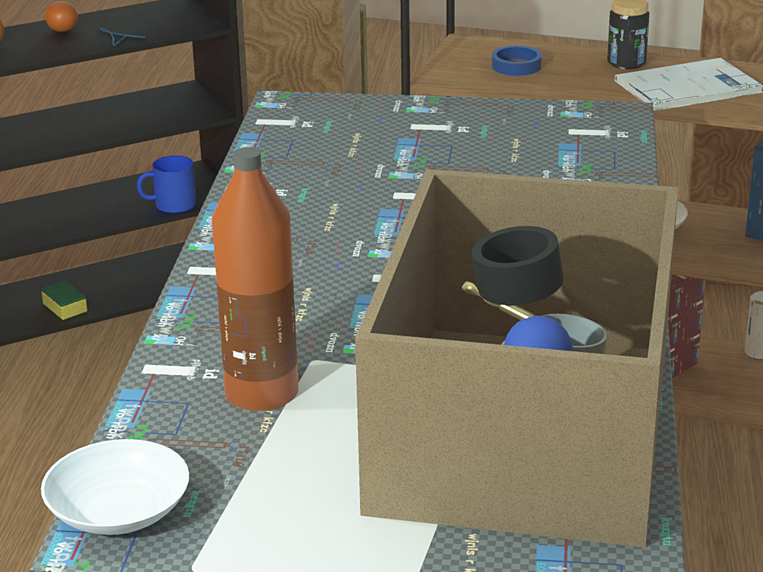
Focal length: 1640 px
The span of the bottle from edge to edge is 9 centimetres.
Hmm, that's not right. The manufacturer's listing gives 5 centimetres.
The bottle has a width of 5 centimetres.
